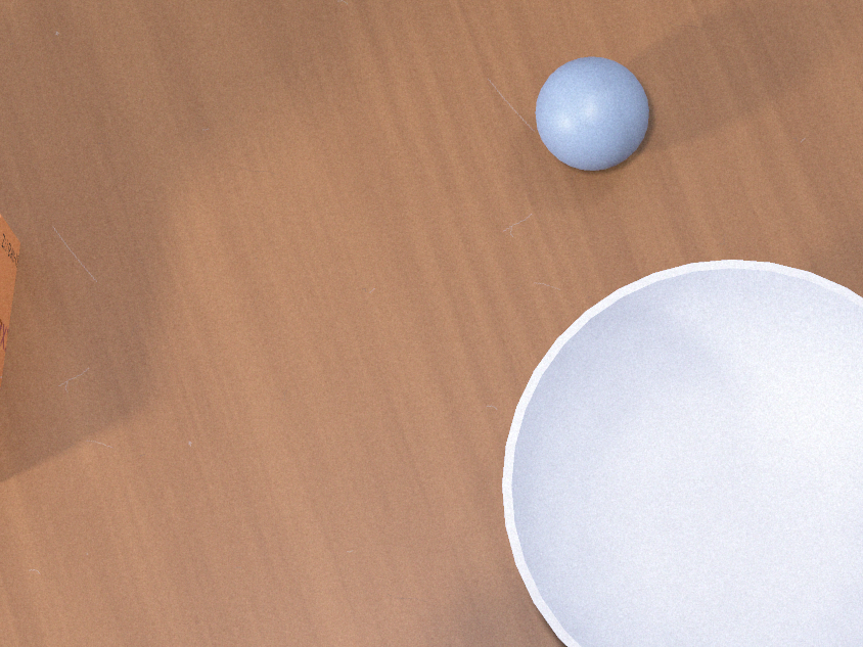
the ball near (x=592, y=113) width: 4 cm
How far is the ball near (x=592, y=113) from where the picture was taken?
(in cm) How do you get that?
Physical size ~ 4.0 cm (your figure)
Edge pixels: (552, 73), (631, 153)
Size in the image = sqrt((631 - 552)**2 + (153 - 73)**2) = 112 px
Focal length ~ 2440 px
Distance from the camera = focal length * physical size / size in the image = 2440 * 4.0 / 112 = 87.1 cm
